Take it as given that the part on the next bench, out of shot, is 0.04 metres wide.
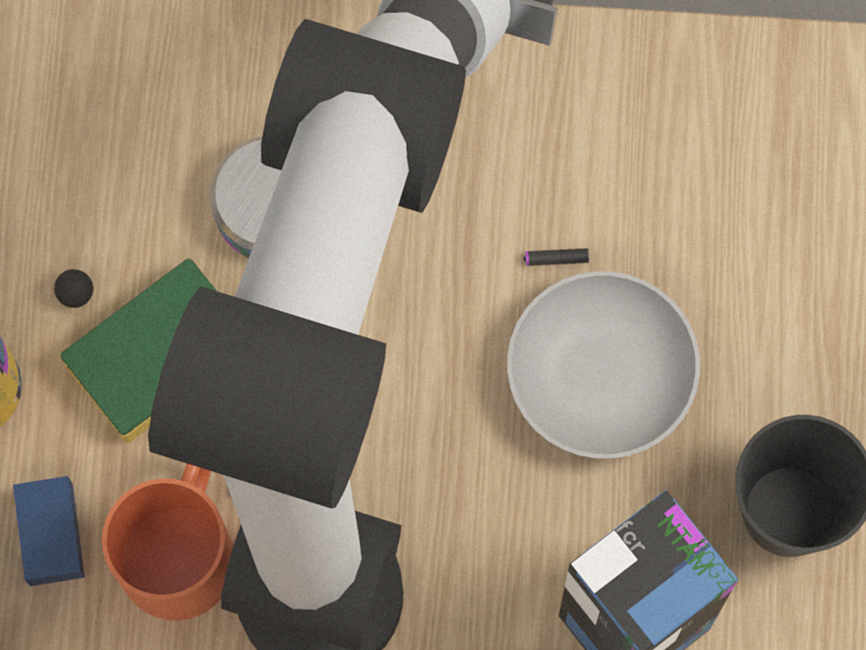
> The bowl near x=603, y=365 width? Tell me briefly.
Around 0.13 metres across.
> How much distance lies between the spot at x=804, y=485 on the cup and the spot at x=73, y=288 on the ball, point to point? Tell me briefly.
Estimated: 0.52 metres.
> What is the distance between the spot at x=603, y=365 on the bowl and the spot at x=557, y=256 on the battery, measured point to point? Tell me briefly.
Straight line: 0.08 metres.
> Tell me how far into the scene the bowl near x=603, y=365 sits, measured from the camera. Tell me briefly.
Depth: 1.9 metres.
